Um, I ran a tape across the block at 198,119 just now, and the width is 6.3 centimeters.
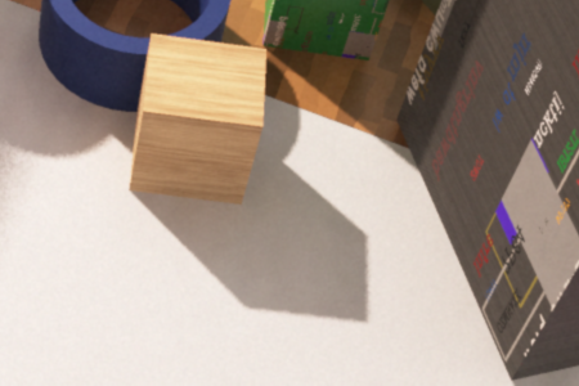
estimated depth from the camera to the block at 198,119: 83.6 centimeters
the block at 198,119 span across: 6.3 centimeters
